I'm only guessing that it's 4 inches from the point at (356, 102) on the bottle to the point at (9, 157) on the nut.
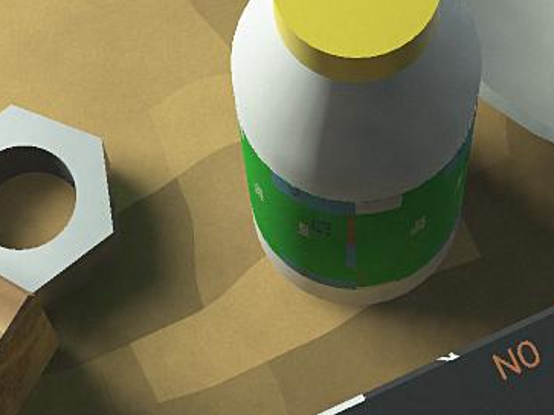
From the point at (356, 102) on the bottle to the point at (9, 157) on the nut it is 5.3 inches.
